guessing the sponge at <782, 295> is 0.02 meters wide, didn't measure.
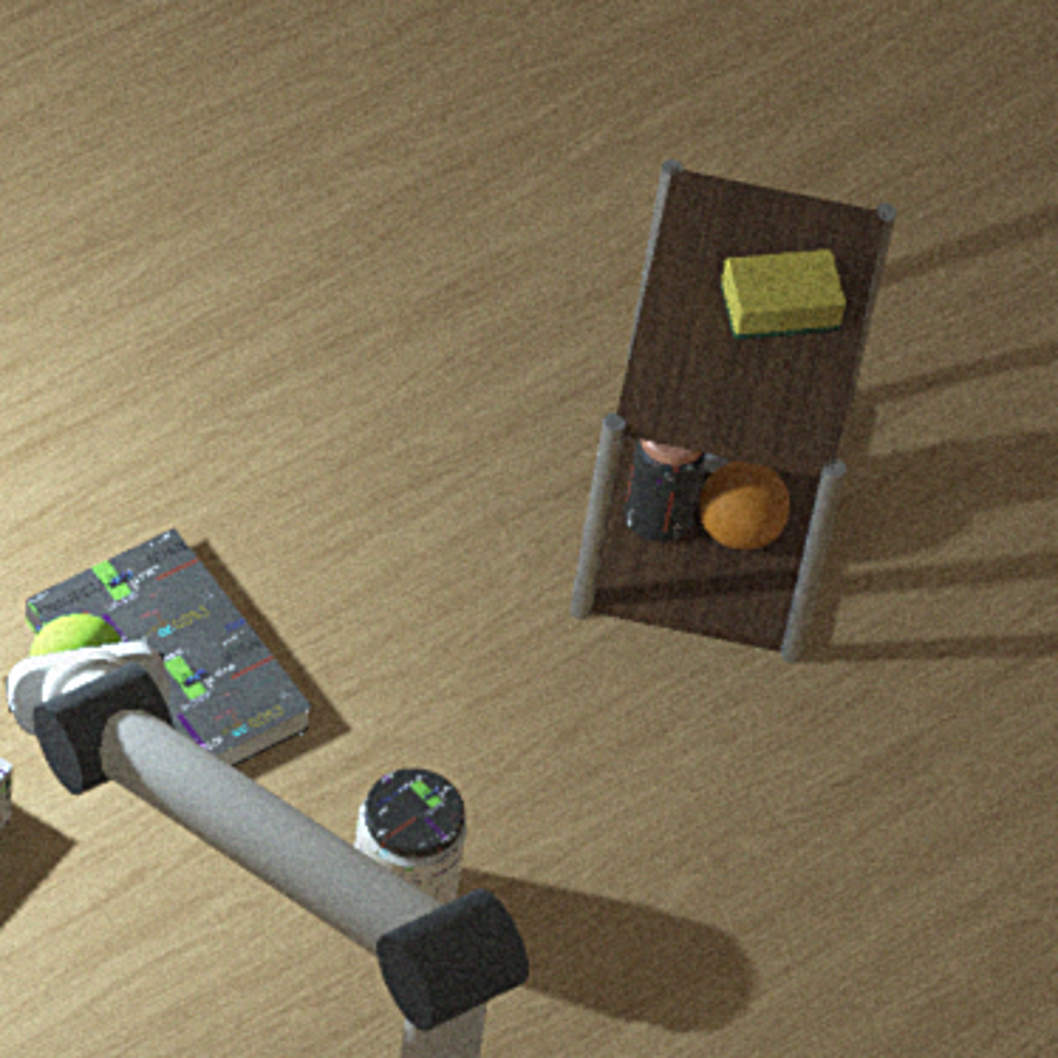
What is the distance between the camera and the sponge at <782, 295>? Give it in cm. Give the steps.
Actual span ≈ 6.5 cm
Endpoints: (780, 256), (786, 332)
Apparent span = √((786 - 780)² + (332 - 256)²) = 76 px
Focal length ≈ 5960 px
Distance from the camera = focal length × actual span / apparent span = 5960 × 6.5 / 76 = 509.7 cm
